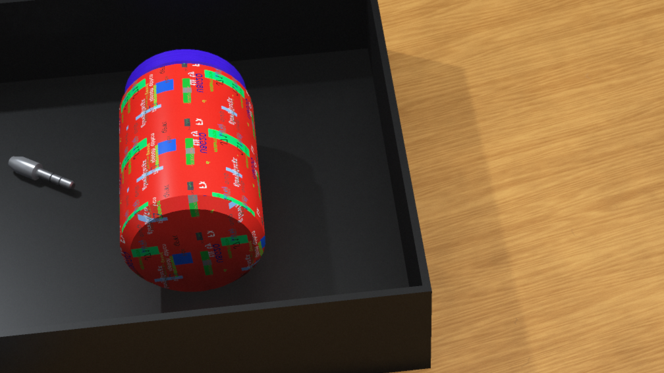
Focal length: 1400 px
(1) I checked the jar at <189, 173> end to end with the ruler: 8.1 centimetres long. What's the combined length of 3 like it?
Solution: 24.3 centimetres.
